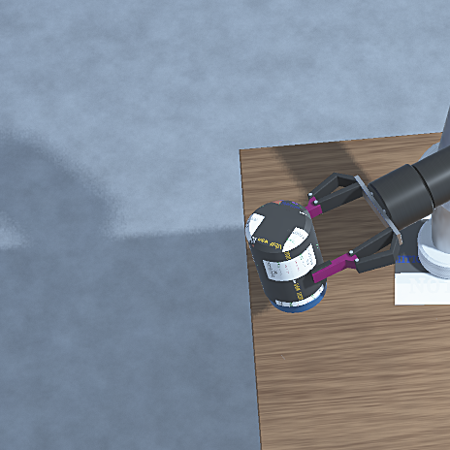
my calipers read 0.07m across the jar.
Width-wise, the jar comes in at 0.07m.
